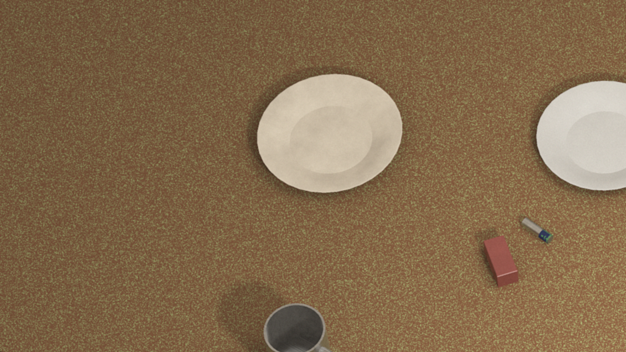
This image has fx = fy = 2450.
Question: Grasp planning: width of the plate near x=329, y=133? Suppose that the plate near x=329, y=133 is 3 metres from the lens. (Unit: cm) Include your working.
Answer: Depth = 300.0 cm (as stated)
Endpoints: (257, 133), (401, 133)
Apparent size = 401 - 257 = 144 px
Real size = depth · apparent size / focal length = 300.0 · 144 / 2450 = 17.6 cm
